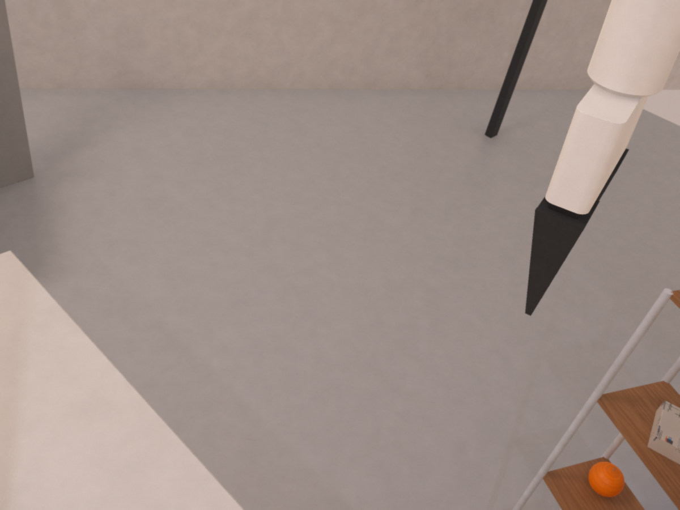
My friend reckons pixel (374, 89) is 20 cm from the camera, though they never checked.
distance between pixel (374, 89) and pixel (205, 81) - 93 cm
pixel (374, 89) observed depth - 346 cm
